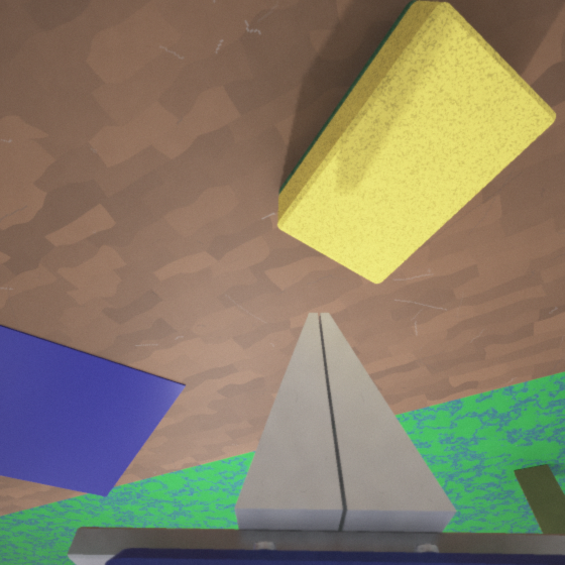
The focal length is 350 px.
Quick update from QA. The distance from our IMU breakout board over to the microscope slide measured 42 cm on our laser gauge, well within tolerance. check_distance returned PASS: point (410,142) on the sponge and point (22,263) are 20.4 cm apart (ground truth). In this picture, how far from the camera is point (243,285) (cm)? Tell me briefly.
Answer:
That's 20.3 cm.
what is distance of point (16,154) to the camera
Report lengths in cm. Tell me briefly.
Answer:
15.7 cm from the camera.
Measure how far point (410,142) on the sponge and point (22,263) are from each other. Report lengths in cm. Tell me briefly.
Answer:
According to the information above, 20.4 cm.
